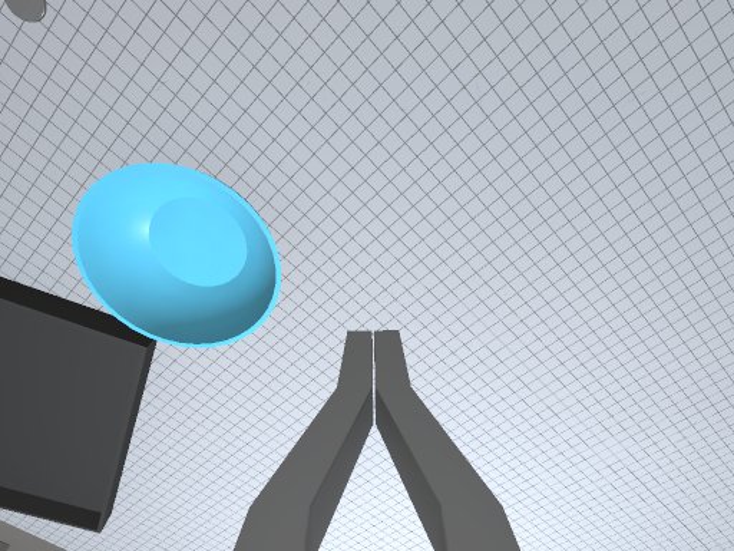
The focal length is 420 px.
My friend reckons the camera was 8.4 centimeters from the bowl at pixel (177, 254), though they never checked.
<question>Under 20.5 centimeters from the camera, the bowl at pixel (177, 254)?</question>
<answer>No</answer>
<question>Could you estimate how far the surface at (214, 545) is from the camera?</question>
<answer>41.6 centimeters</answer>
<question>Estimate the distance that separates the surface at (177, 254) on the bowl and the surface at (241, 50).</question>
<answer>12.3 centimeters</answer>
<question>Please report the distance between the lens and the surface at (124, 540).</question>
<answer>41.4 centimeters</answer>
